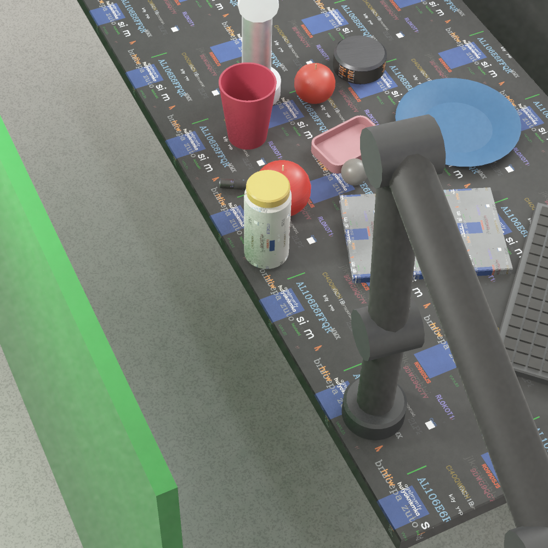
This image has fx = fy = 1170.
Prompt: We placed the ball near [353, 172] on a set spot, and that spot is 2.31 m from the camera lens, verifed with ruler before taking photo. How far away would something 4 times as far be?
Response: That would be 9.24 m.

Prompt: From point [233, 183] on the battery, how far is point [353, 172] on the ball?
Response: Straight line: 0.24 m.

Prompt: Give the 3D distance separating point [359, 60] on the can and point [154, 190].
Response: Straight line: 1.34 m.

